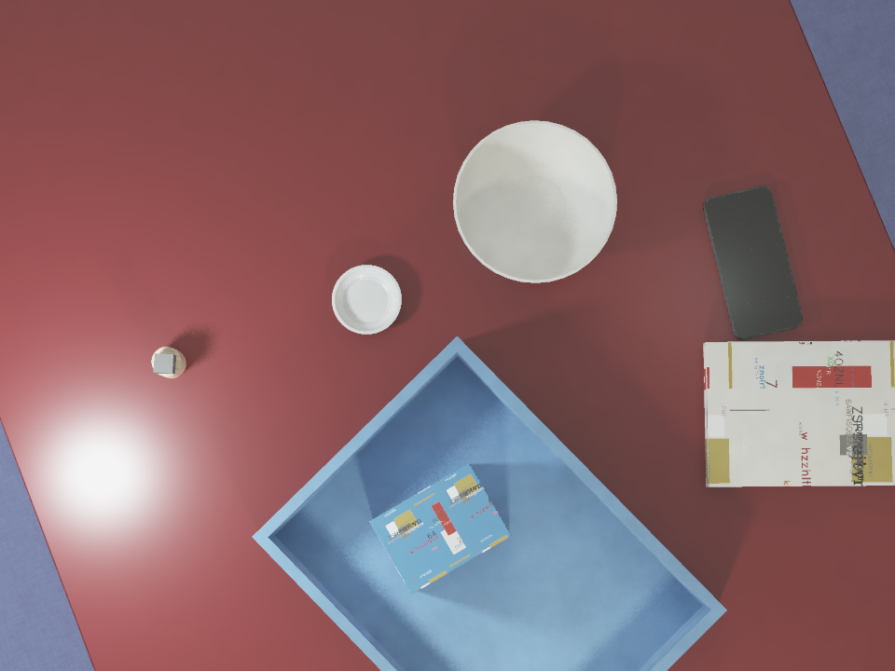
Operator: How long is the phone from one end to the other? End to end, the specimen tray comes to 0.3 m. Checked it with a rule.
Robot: Approx. 0.16 m
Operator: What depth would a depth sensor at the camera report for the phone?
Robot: Approx. 2.06 m
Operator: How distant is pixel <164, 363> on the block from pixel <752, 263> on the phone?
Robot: Approx. 0.64 m
